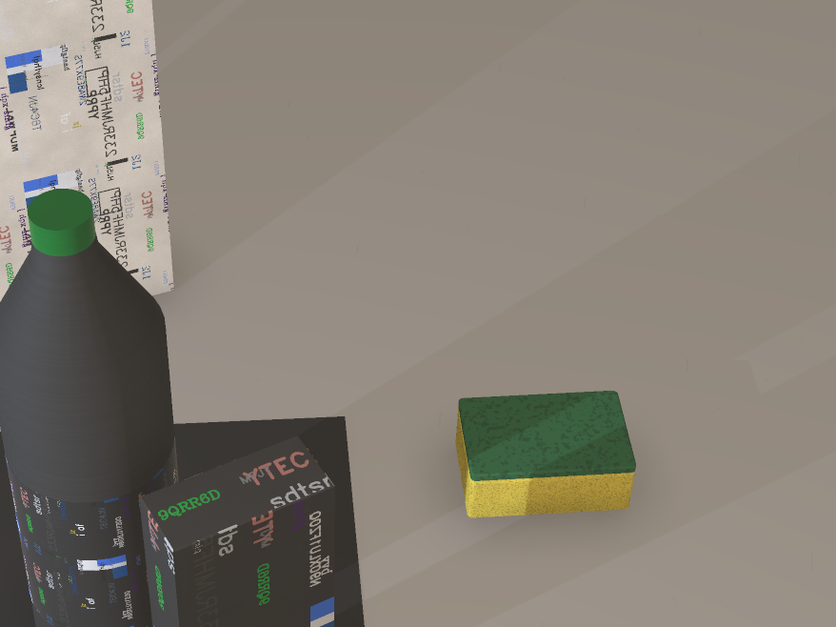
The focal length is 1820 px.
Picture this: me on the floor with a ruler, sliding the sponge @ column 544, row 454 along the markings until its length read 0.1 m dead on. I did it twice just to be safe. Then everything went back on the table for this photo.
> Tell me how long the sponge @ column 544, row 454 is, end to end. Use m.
0.1 m
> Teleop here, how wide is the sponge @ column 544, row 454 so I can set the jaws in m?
0.071 m
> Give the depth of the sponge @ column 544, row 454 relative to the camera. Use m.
1.046 m
